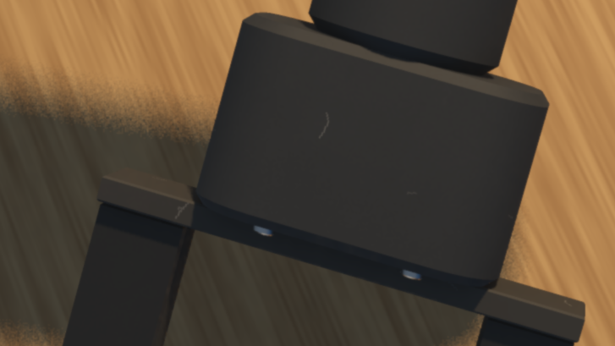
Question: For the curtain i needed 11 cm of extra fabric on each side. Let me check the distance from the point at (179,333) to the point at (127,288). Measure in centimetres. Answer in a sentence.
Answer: In the real scene, the point at (179,333) and the point at (127,288) are separated by 12.6 cm, point to point.

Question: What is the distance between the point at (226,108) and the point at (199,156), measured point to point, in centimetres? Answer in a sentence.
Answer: Measured in 3D, the distance from the point at (226,108) to the point at (199,156) is 15.5 cm.

